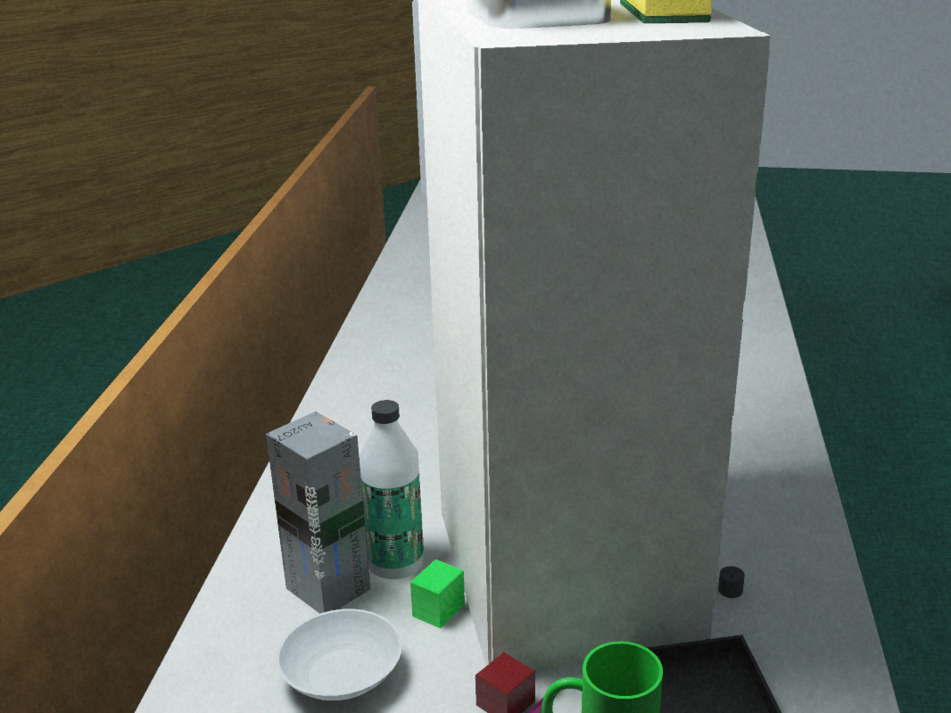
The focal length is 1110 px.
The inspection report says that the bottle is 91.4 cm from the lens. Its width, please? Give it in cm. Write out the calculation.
Distance from the camera ≈ 91.4 cm (from the question)
Opposite edges: (362, 491), (420, 486)
Size in the image = √((420 − 362)² + (491 − 486)²) = 58 px
Real size = distance from the camera × size in the image / focal length = 91.4 × 58 / 1110 = 4.8 cm
